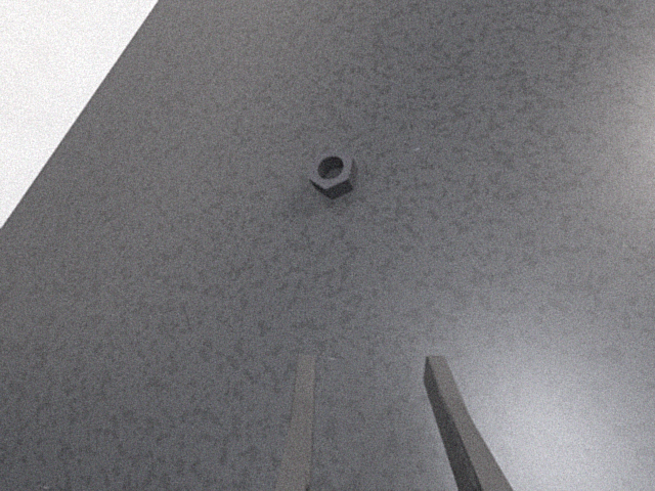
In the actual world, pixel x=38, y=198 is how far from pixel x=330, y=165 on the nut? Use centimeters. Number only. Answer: 40.5
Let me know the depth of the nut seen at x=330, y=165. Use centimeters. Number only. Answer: 35.2
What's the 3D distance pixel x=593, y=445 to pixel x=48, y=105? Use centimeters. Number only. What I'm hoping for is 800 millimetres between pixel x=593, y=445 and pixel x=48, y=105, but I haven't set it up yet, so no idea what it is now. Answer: 75.9
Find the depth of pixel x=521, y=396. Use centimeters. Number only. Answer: 24.4
